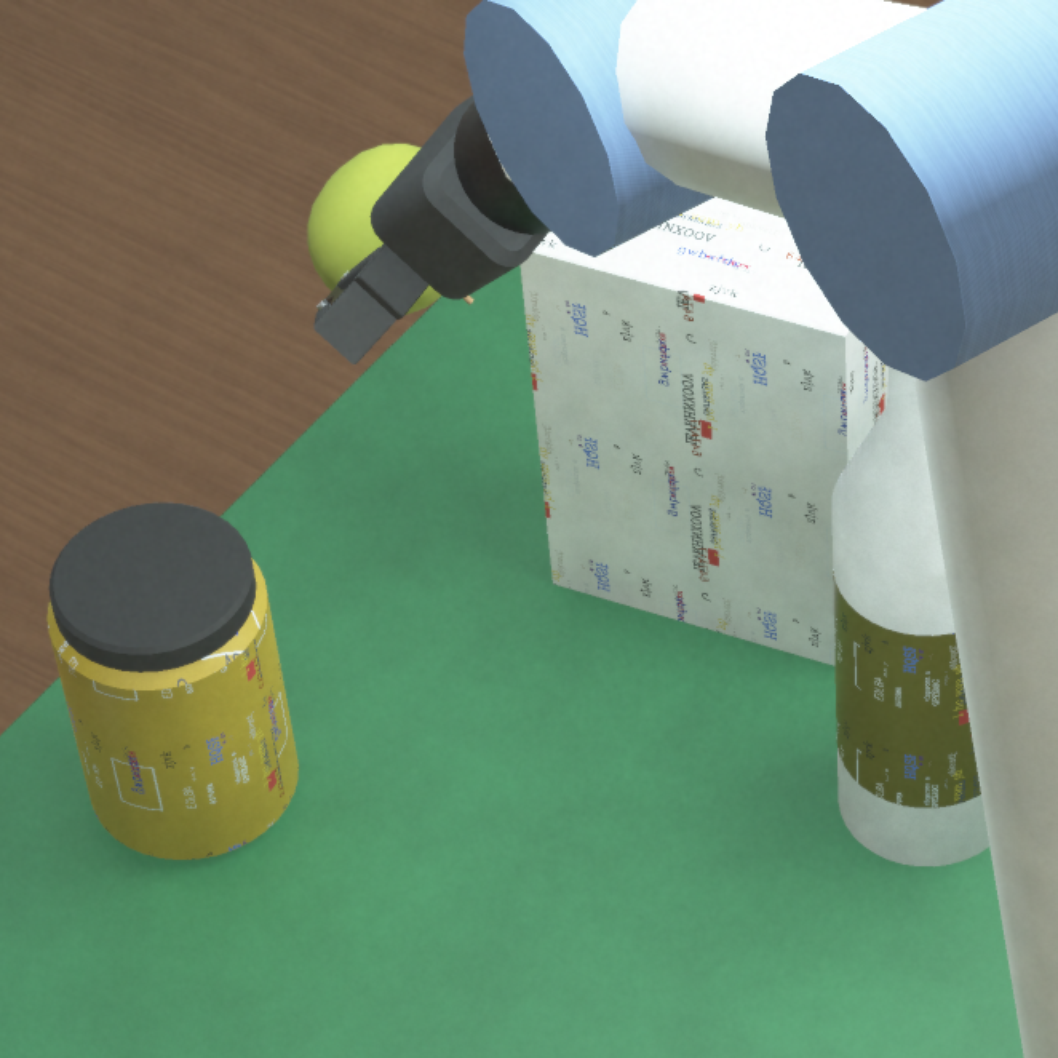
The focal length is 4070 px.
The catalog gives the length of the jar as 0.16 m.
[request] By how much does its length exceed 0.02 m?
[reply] Going by the figure you gave, it's 0.14 m.
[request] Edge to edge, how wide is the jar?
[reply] Edge to edge, the jar spans 0.09 m.
